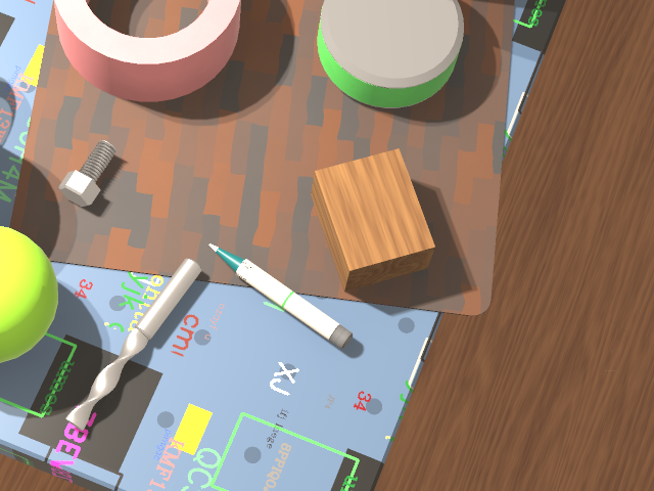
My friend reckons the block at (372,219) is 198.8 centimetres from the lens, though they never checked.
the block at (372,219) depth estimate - 97.9 centimetres
